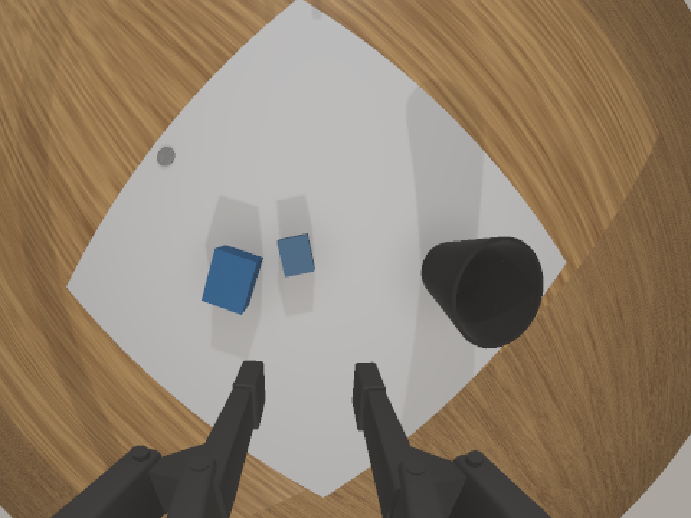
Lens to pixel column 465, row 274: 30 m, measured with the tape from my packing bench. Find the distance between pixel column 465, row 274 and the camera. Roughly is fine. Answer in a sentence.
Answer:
I think there's been a mix-up: it looks like 30 centimeters, not 30 m.
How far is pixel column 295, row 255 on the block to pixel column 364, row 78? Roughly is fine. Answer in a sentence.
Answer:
It comes to 18 centimeters.
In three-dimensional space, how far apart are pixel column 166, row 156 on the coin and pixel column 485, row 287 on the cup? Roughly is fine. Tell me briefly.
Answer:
Around 33 centimeters.
